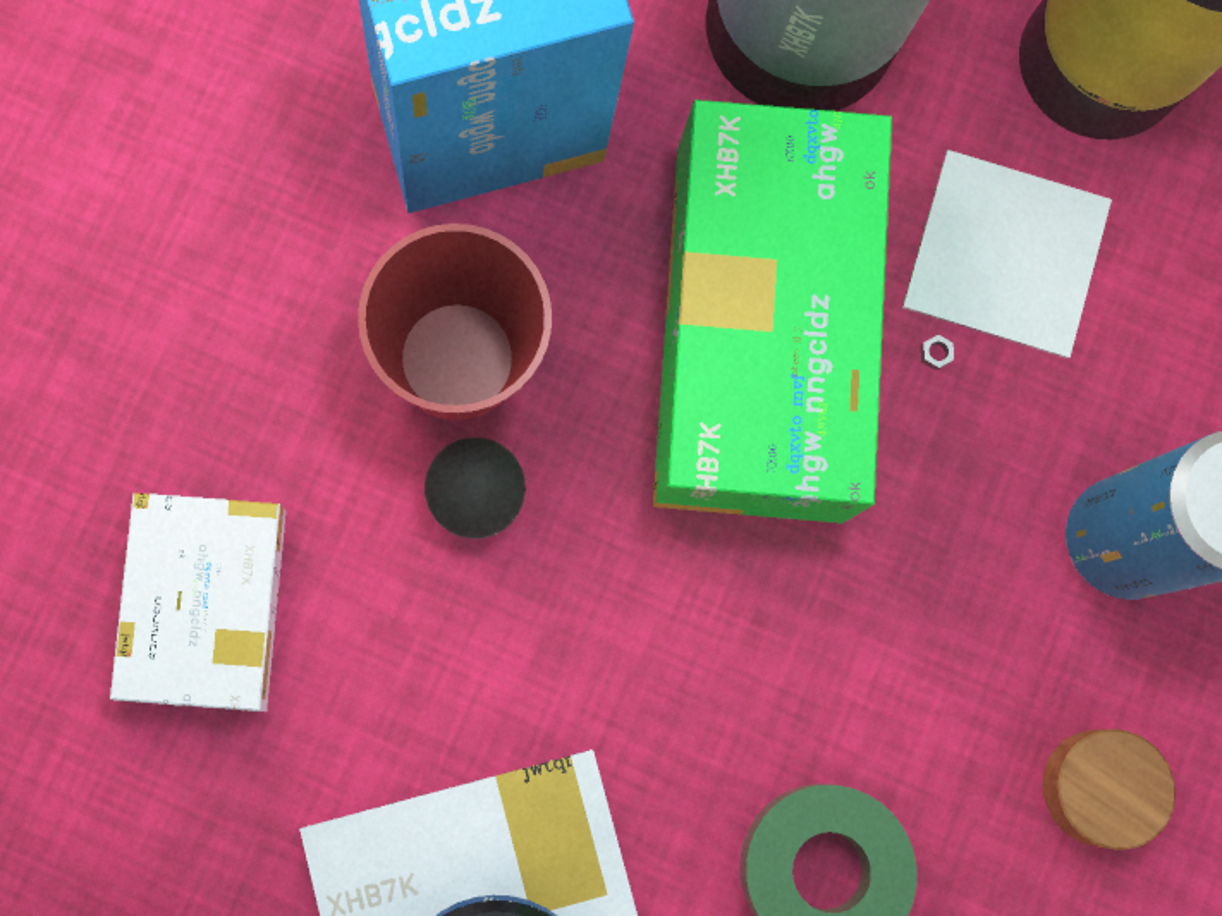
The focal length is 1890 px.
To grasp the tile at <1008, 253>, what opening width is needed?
3 inches
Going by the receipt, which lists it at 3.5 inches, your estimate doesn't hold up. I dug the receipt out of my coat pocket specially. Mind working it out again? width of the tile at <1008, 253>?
3.5 inches
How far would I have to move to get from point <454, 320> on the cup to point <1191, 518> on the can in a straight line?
14.5 inches
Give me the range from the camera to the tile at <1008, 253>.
38.5 inches
